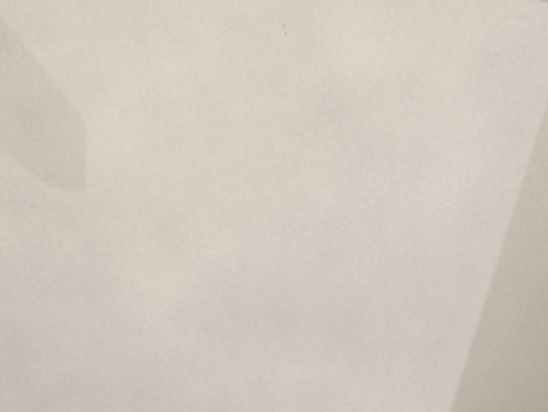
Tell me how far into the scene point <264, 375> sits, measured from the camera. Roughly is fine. roughly 16 centimeters
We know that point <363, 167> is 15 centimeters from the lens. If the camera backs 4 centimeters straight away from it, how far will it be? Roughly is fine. 19 centimeters
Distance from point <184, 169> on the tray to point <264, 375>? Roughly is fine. roughly 5 centimeters
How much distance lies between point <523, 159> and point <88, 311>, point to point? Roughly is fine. roughly 9 centimeters
